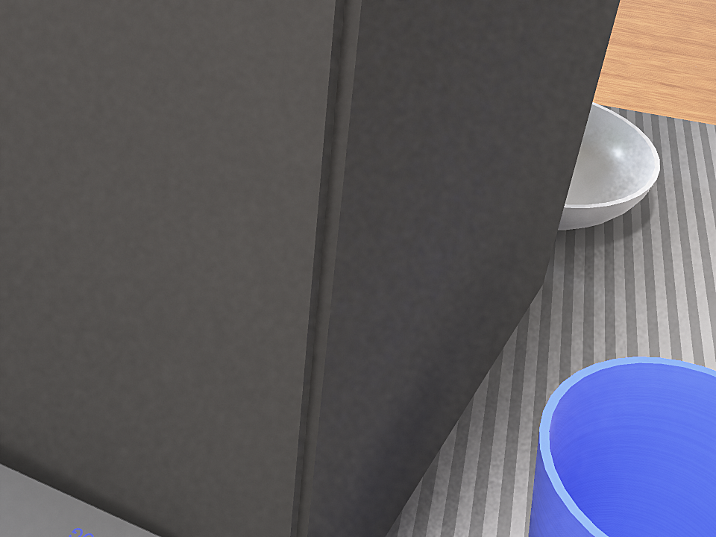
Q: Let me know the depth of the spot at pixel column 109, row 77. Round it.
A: Around 22 cm.
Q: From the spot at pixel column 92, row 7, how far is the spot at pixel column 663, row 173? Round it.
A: Around 48 cm.
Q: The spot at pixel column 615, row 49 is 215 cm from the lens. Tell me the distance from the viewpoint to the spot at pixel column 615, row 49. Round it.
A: 215 cm.
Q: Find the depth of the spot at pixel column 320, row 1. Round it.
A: Around 17 cm.
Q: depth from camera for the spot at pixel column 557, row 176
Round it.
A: Around 41 cm.
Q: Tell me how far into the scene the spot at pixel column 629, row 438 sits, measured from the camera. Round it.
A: Around 32 cm.
